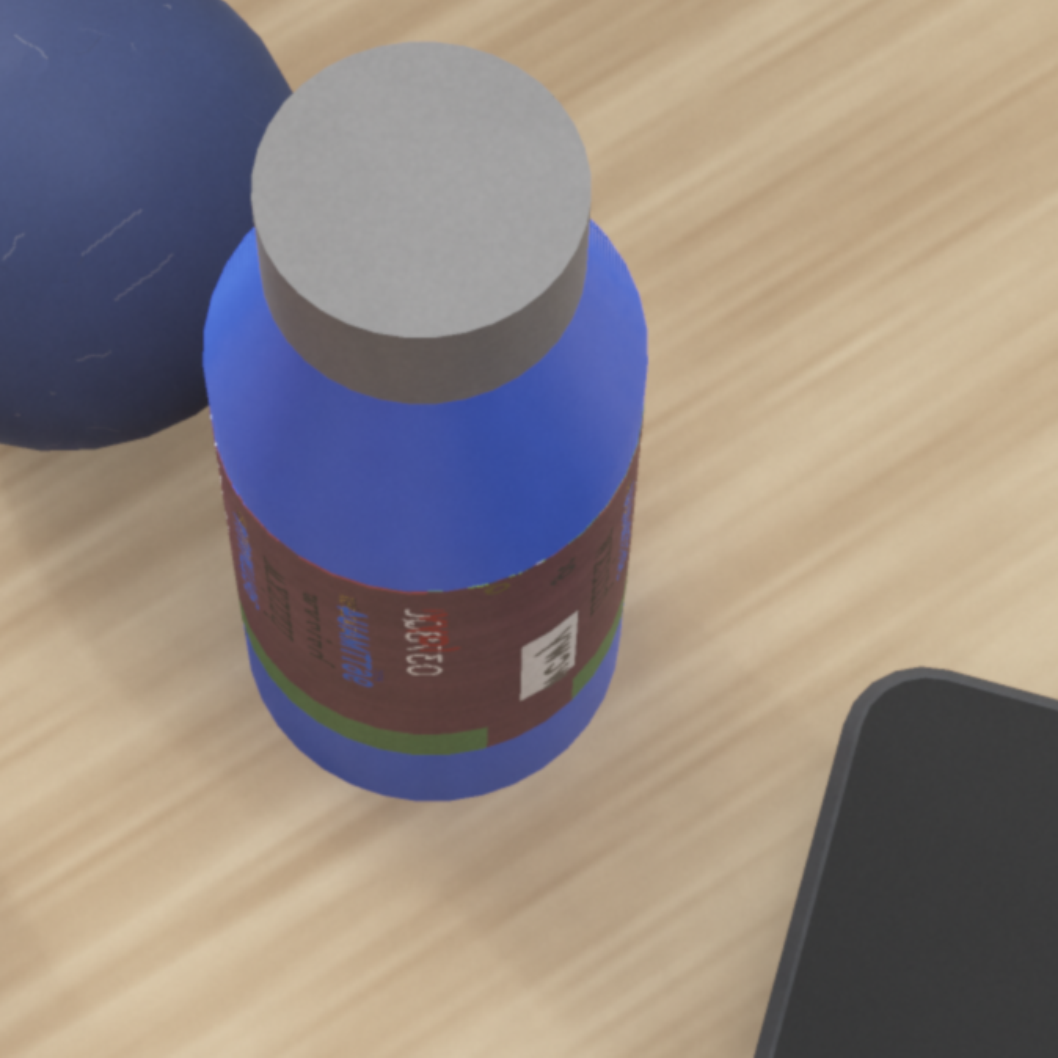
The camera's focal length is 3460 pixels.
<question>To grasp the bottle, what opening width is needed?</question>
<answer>4.1 centimetres</answer>
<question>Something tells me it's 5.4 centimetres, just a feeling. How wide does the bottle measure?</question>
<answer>4.1 centimetres</answer>
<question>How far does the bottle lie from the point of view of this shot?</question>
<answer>31.3 centimetres</answer>
